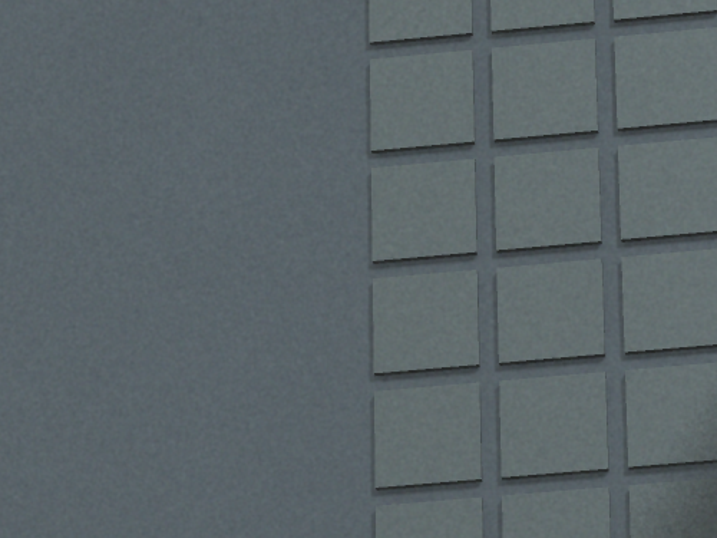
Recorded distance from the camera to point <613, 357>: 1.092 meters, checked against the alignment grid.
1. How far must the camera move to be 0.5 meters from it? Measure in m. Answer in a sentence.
Going by the figure you gave, it's 0.592 meters.
